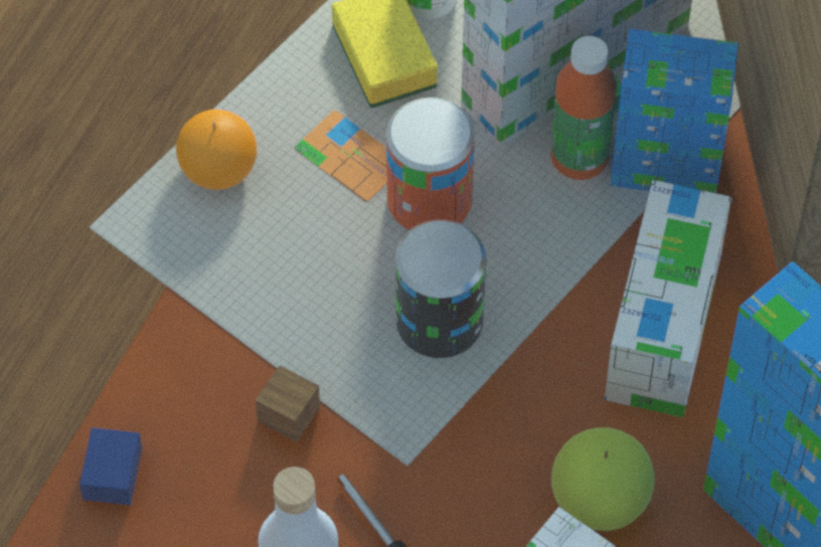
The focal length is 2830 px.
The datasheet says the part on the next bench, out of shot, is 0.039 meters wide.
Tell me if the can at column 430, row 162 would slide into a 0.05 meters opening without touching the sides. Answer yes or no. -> No.
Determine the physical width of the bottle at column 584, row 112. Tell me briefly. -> Maybe 0.05 meters.
